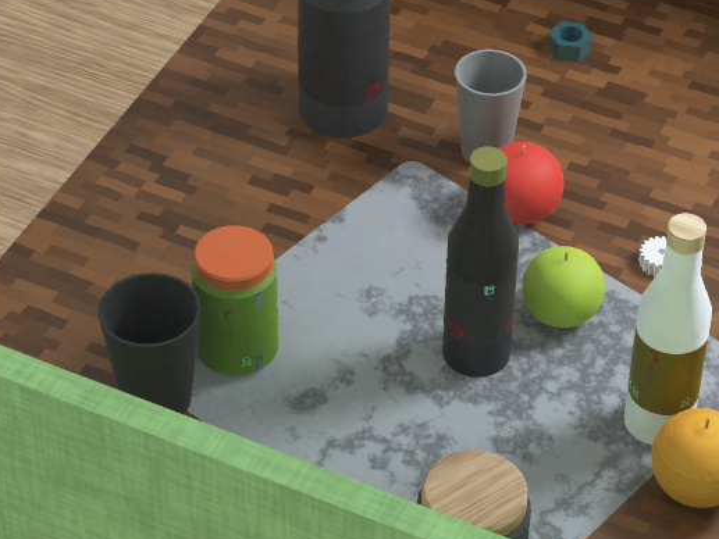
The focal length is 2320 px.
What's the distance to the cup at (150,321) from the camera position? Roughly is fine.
2 m
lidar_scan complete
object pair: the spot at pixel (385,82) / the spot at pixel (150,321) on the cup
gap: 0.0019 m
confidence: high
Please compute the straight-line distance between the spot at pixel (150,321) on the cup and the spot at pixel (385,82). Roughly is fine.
About 0.4 m, going by the photo. Is 0.0019 m a typo?
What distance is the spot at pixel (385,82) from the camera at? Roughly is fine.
2.2 m
